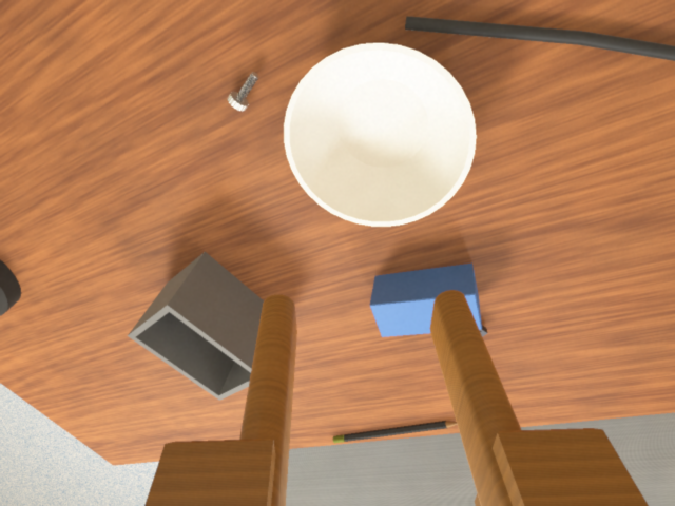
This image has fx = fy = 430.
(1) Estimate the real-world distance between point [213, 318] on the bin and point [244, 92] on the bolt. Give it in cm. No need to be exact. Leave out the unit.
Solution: 16
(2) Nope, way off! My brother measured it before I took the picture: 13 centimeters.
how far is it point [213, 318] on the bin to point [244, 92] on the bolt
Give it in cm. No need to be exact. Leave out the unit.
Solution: 13
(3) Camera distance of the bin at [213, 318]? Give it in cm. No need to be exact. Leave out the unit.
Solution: 25
